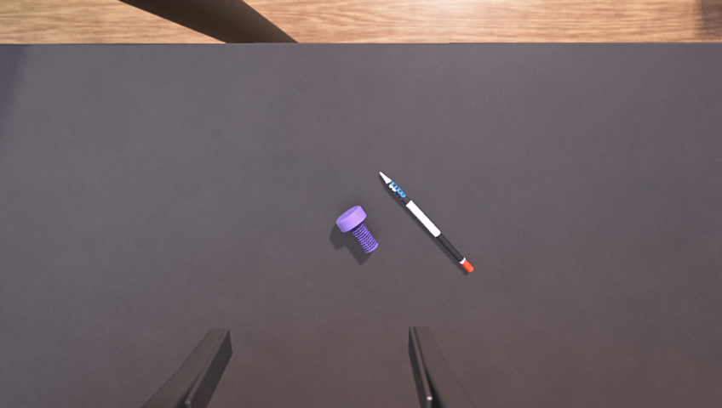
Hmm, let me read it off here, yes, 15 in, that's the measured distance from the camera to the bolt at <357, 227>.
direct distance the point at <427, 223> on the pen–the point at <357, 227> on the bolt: 3.1 in
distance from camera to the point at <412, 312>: 16.9 in
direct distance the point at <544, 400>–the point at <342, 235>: 13.1 in
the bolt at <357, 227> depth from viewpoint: 15 in
